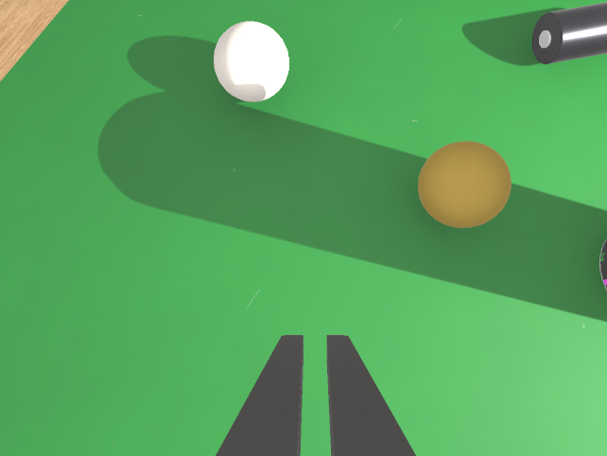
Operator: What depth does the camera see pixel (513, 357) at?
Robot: About 184 mm.
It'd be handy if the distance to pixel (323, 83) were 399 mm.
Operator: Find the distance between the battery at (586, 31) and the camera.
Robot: About 207 mm.
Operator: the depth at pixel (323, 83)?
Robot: About 231 mm.
